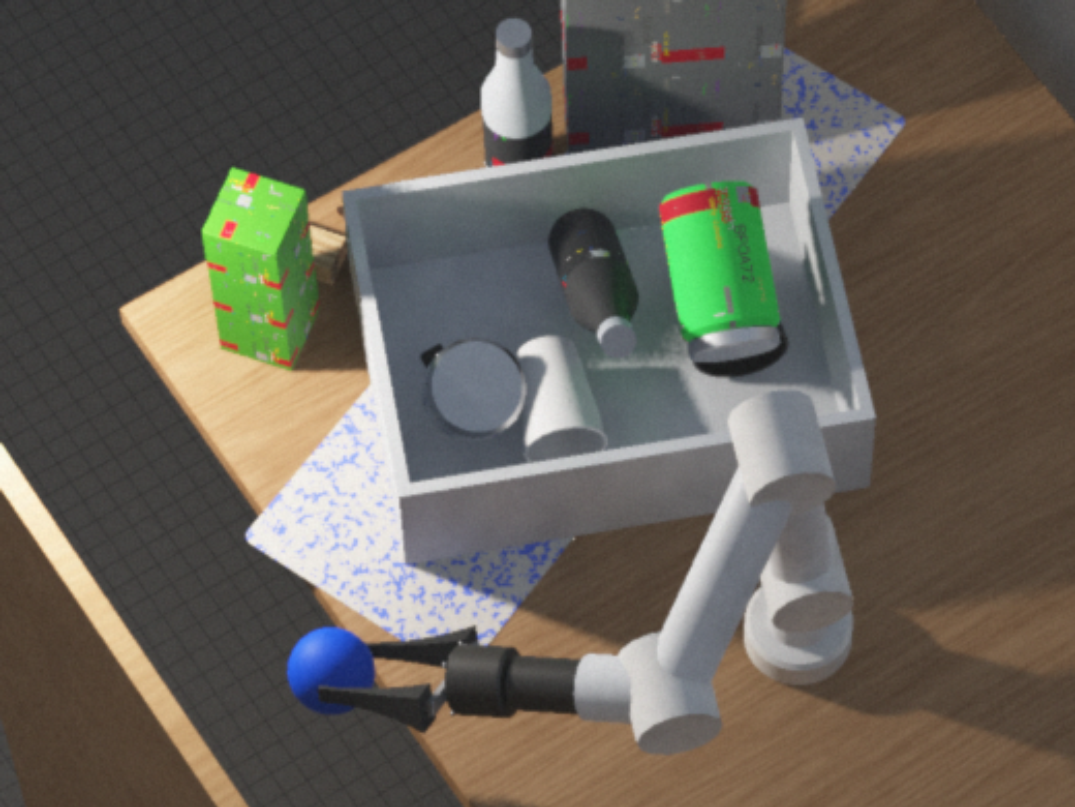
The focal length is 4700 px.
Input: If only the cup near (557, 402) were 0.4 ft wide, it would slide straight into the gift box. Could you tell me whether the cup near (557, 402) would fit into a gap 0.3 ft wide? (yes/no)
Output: yes
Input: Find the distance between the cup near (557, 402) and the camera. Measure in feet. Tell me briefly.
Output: Approximately 13 ft.
